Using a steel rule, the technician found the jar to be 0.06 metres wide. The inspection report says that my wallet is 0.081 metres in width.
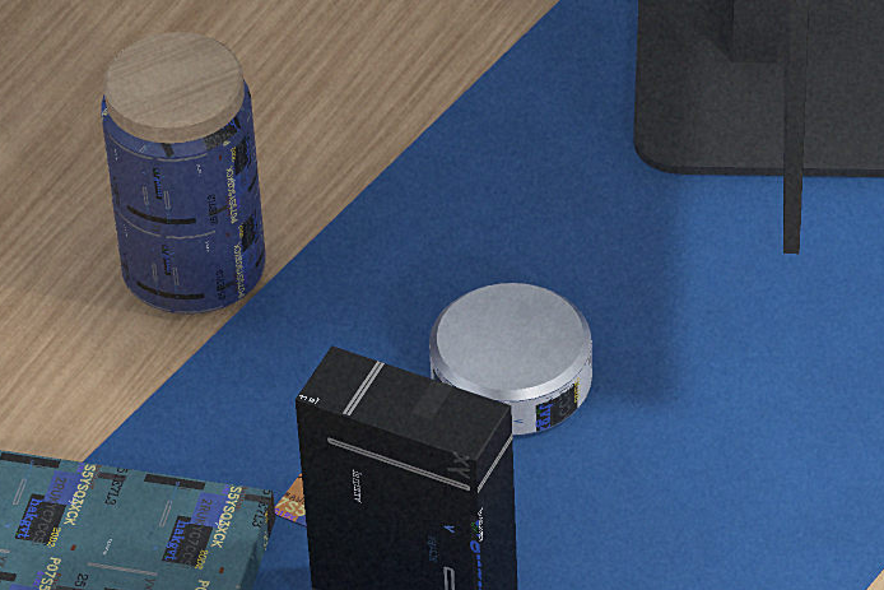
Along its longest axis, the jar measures 0.12 metres.
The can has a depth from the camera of 1.73 metres.
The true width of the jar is 0.06 metres.
